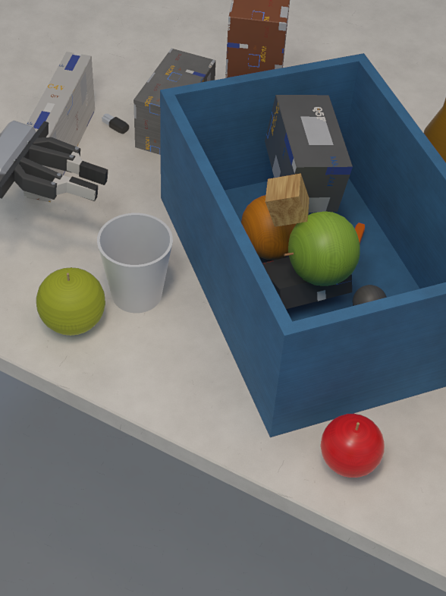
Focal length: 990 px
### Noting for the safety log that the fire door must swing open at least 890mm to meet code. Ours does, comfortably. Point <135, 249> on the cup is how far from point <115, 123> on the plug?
about 268mm

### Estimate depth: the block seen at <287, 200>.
about 1048mm

